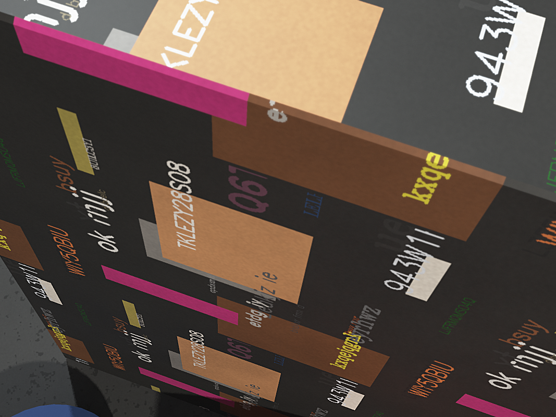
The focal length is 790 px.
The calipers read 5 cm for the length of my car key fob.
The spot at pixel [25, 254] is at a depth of 20 cm.
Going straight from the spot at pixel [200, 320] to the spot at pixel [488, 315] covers 8 cm.
